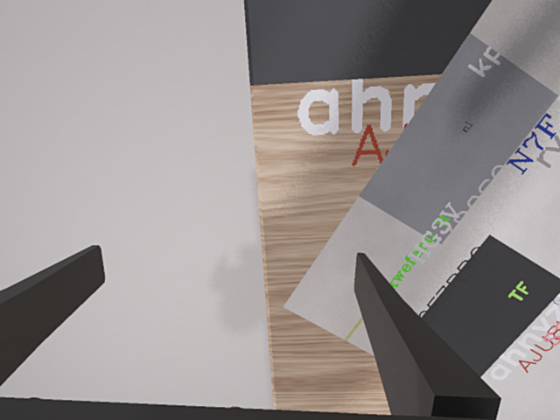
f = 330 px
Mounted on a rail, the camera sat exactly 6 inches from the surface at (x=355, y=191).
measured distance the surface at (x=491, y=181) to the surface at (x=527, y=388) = 5 inches
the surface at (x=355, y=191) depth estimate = 6 inches
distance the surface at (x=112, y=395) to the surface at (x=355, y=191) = 53 inches
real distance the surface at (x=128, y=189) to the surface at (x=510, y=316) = 38 inches
